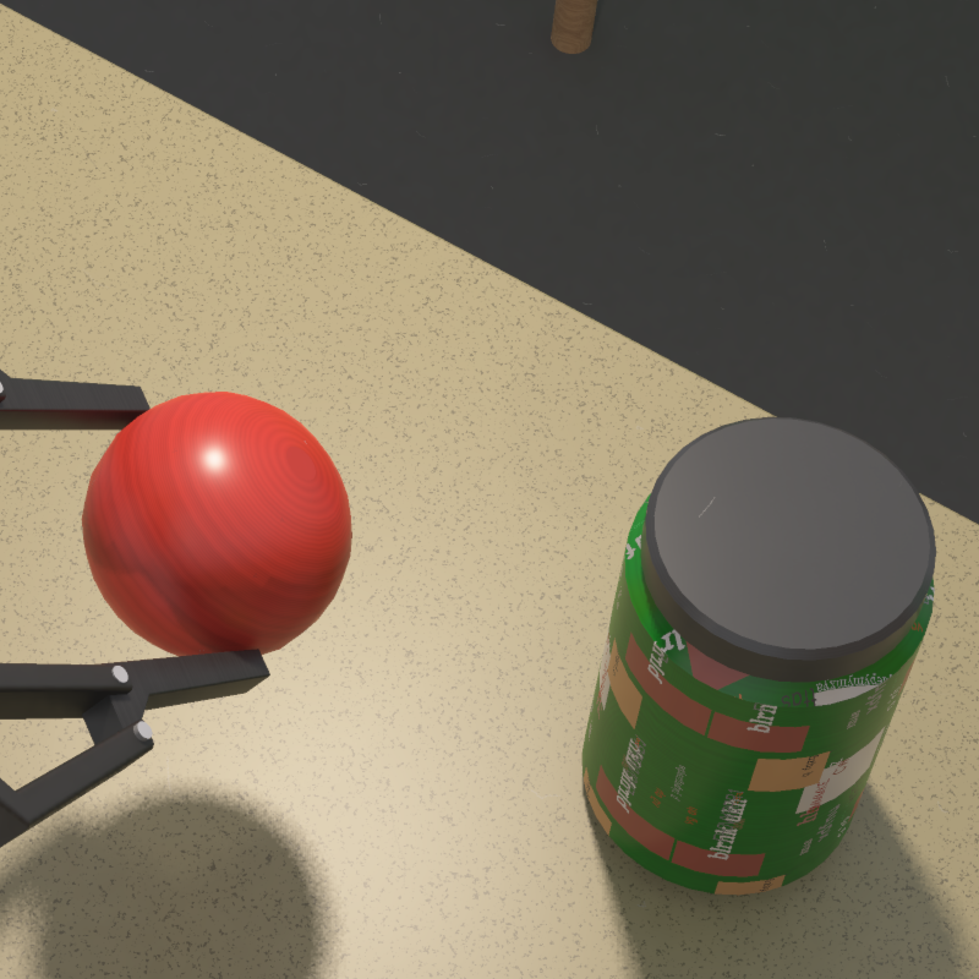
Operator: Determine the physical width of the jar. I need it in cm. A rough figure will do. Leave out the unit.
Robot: 8
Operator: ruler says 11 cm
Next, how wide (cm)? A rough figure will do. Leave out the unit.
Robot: 11
